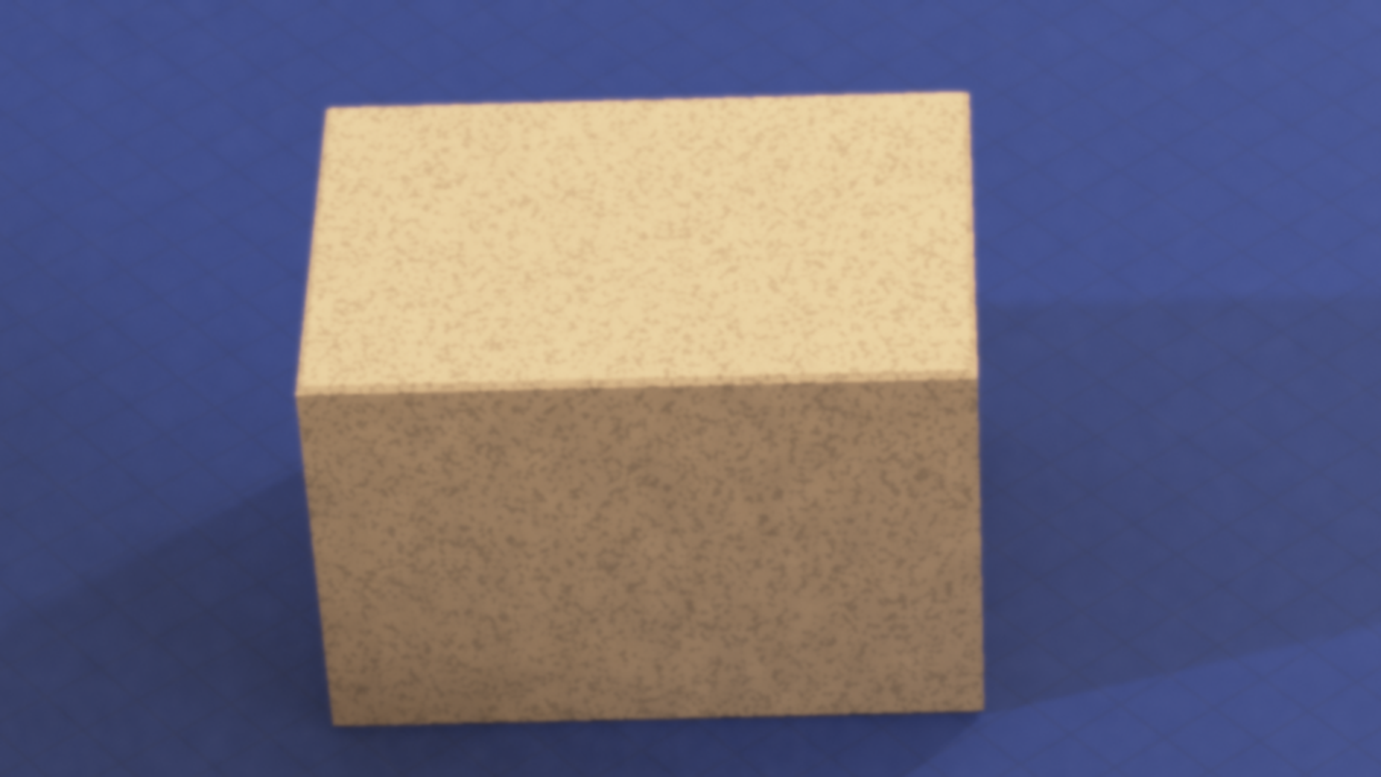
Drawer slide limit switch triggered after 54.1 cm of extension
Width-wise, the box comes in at 8.4 cm.
